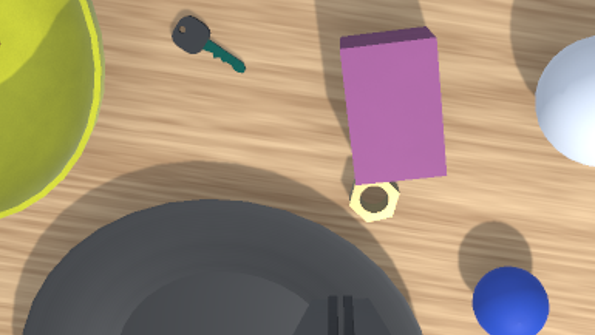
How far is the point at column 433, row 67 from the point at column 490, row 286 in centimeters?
Going straight from the point at column 433, row 67 to the point at column 490, row 286 covers 13 cm.
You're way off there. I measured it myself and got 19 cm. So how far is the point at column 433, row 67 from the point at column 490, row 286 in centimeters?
Measured in 3D, the distance from the point at column 433, row 67 to the point at column 490, row 286 is 19 cm.
